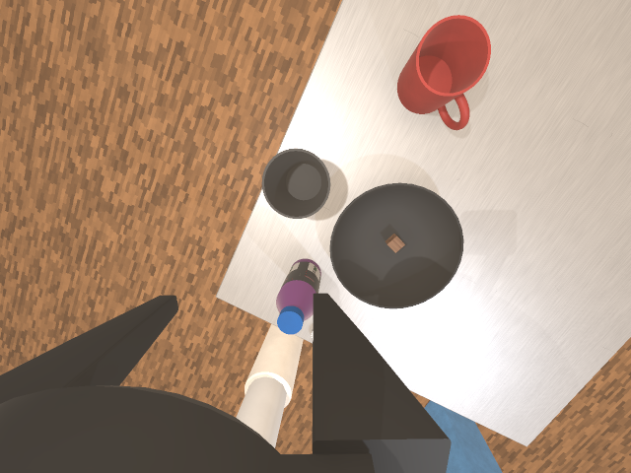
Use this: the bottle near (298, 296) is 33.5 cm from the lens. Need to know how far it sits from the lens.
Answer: You said it's 33.5 cm.
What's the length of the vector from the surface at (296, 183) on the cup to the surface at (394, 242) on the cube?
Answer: I get 17.7 cm.
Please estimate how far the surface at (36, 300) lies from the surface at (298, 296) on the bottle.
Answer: 197.2 cm
